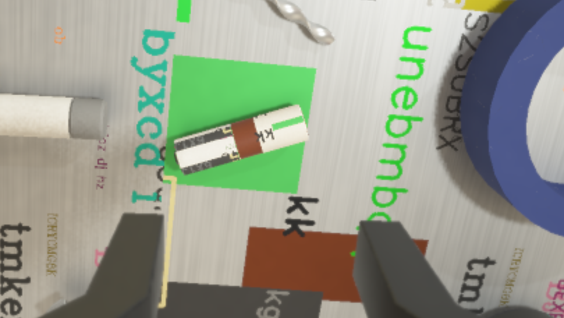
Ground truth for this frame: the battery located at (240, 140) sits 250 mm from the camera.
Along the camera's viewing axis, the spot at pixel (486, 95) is 251 mm out.
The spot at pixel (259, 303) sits 298 mm from the camera.
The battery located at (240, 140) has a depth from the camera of 250 mm.
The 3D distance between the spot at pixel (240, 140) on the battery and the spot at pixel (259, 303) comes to 92 mm.
